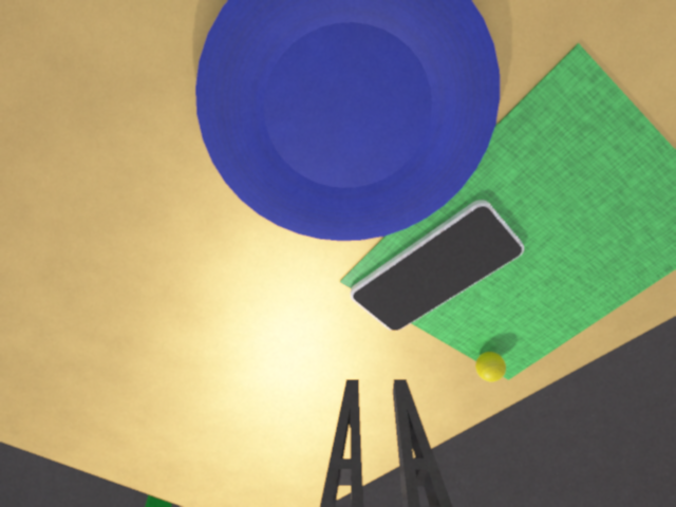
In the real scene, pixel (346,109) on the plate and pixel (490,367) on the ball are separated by 12.1 in, point to point.
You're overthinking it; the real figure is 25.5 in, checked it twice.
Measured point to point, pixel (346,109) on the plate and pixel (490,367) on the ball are 25.5 in apart.
